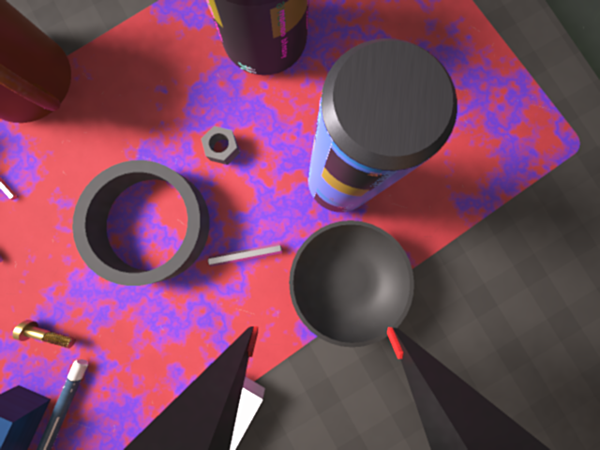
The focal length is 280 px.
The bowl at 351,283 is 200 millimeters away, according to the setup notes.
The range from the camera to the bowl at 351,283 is 200 millimeters.
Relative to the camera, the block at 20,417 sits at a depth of 173 millimeters.
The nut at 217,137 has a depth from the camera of 205 millimeters.
